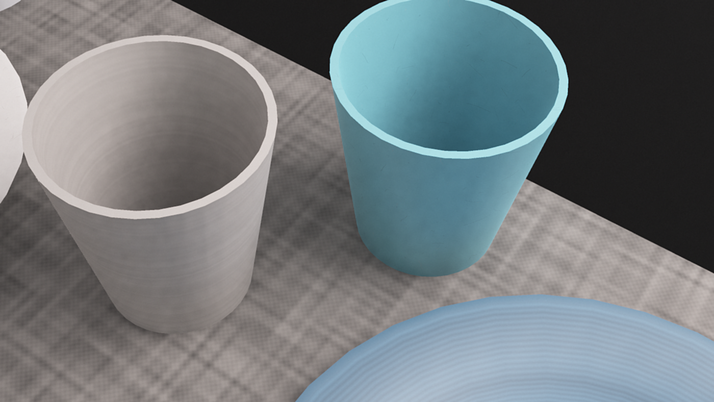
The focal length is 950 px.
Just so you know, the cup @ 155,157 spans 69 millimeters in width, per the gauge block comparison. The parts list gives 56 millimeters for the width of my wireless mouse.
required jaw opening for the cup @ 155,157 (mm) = 69
